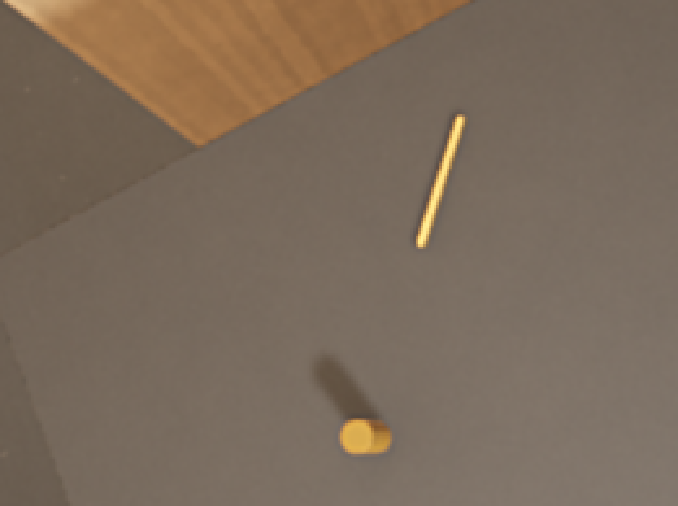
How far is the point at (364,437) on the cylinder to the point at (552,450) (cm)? 9.7
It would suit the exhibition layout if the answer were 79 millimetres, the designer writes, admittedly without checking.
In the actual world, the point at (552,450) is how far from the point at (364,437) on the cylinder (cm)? 9.7
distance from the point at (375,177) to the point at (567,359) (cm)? 14.4
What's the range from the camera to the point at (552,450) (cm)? 45.2
